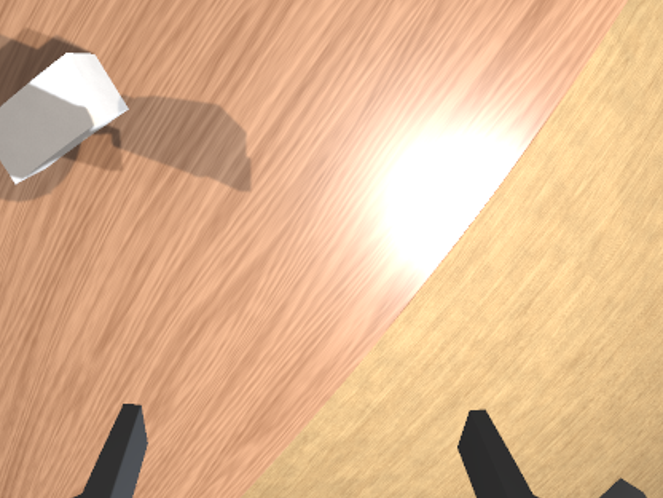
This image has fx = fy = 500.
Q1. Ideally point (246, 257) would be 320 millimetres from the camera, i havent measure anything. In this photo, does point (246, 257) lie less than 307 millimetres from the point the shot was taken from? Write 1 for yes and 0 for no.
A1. 1

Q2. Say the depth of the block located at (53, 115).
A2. Approximately 191 millimetres.

